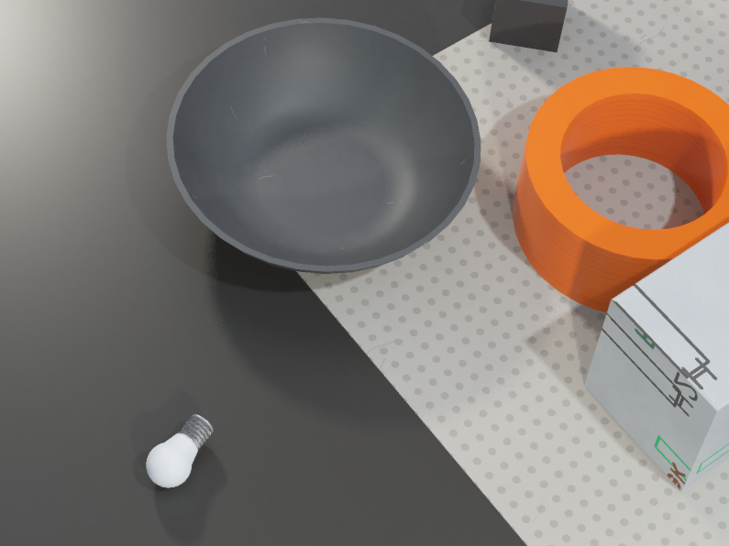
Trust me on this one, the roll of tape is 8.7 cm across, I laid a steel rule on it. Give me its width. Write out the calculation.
Actual size = 8.7 cm, as given
No estimate is needed, so the answer is 8.7 cm.
